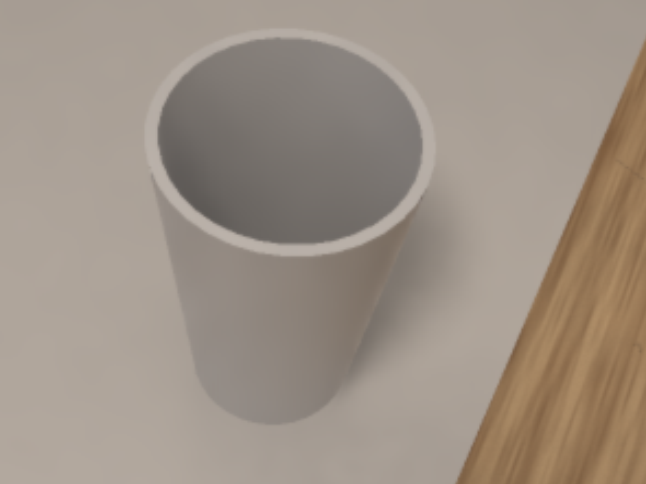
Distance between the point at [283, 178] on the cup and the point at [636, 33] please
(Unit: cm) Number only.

18.4

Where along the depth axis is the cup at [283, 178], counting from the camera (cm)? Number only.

32.8

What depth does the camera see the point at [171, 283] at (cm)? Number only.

36.9

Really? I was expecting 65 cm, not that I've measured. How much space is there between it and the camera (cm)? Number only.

36.9

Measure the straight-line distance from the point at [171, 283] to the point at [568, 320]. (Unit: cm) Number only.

12.5

